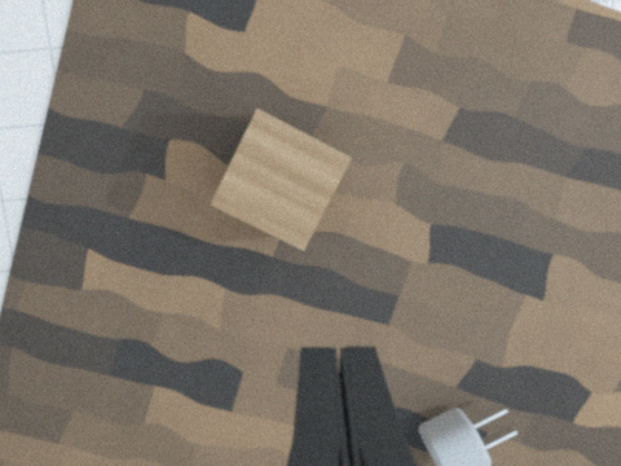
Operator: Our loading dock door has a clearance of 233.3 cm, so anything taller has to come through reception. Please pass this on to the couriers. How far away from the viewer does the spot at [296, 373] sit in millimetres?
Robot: 263 millimeters.
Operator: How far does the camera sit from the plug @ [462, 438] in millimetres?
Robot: 248 millimeters.
